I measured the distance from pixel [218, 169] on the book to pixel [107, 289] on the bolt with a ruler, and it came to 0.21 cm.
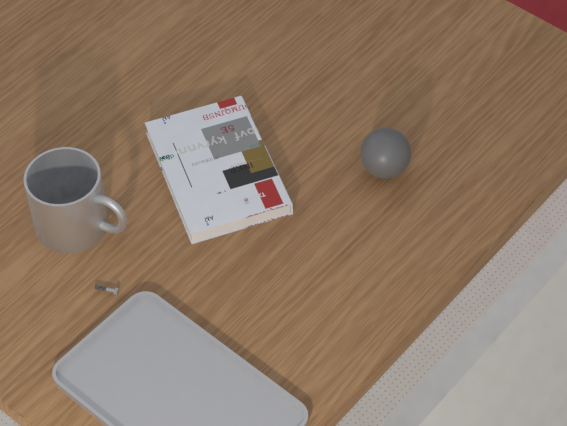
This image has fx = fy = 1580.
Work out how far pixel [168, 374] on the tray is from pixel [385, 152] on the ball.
0.37 m

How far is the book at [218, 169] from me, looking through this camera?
1.91 m

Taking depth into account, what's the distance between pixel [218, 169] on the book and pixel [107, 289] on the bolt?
Roughly 0.21 m. The 0.21 cm figure must have the wrong number or unit.

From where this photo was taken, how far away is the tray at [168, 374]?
1.75 m

